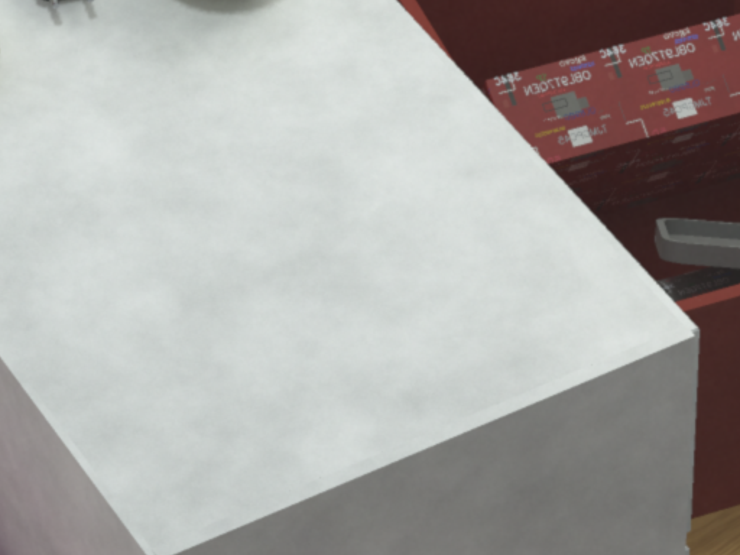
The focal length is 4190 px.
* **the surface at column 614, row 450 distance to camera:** 2.09 m
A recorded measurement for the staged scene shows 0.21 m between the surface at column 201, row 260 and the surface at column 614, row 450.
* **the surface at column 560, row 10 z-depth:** 2.42 m
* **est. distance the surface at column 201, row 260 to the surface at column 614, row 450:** 0.21 m
